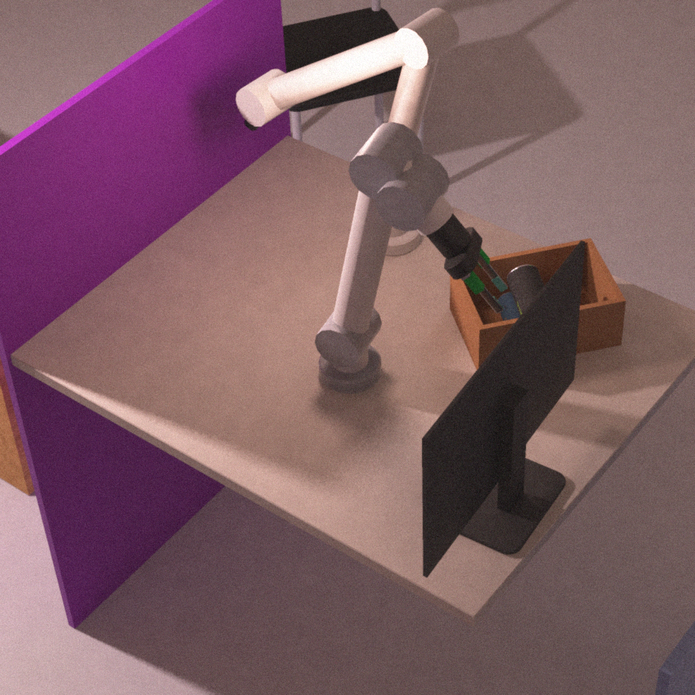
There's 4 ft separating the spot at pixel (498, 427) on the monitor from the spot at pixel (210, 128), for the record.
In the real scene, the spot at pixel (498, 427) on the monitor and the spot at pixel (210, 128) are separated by 4 ft, point to point.
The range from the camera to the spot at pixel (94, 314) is 12 ft.
